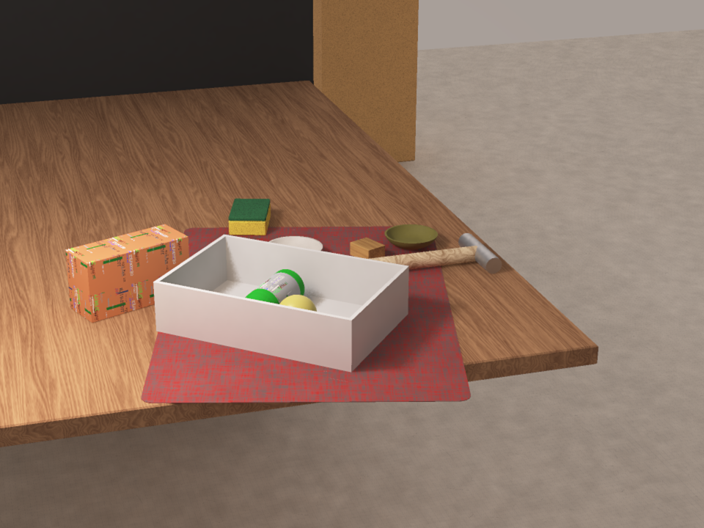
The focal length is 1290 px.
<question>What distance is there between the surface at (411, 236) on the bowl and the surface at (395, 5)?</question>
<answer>Estimated: 2.76 m.</answer>
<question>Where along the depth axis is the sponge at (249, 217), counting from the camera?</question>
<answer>2.14 m, roughly.</answer>
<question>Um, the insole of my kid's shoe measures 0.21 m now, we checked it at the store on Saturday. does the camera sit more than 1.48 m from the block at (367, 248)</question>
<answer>yes</answer>
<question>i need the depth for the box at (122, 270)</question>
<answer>Its depth is about 1.84 m.</answer>
